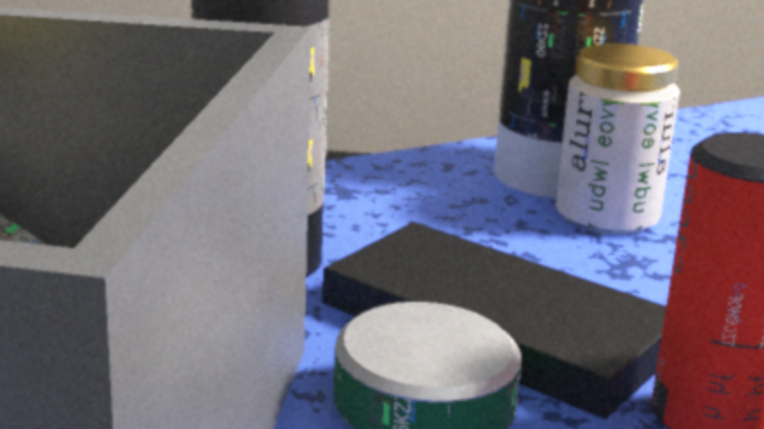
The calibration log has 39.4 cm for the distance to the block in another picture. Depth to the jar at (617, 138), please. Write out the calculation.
Actual size ≈ 6.3 cm
Edge pixels: (564, 131), (669, 146)
Apparent size = √((669 - 564)² + (146 - 131)²) = 106 px
Focal length ≈ 1120 px
Distance = focal length · actual size / apparent size = 1120 · 6.3 / 106 = 66.6 cm
